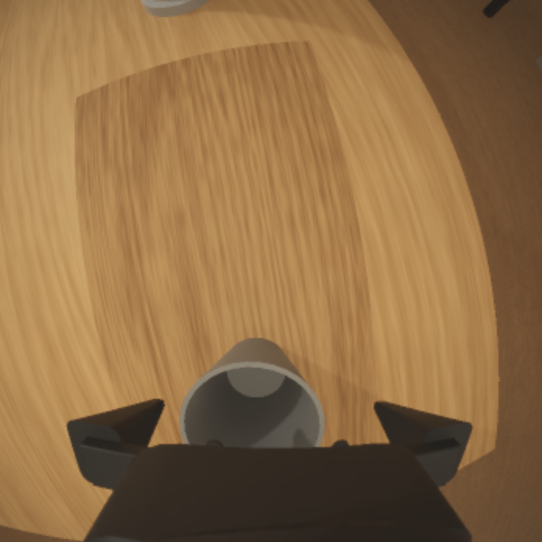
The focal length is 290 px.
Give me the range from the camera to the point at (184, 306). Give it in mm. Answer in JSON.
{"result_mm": 254}
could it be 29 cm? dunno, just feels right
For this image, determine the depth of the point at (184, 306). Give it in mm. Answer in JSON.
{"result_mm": 254}
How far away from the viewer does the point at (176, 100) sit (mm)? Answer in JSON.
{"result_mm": 251}
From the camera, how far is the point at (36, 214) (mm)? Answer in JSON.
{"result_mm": 249}
